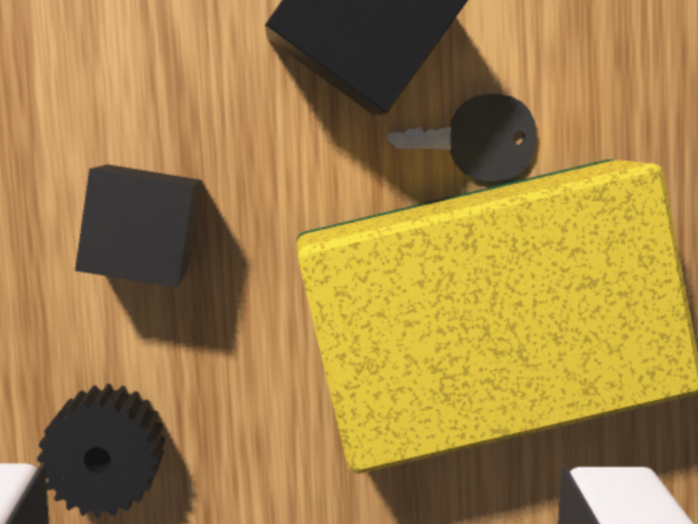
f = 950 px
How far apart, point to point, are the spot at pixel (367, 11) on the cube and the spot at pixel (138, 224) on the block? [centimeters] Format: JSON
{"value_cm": 9}

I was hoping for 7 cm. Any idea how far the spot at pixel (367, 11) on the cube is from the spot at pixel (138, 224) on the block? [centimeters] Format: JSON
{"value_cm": 9}

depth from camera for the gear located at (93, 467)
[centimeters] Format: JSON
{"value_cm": 28}

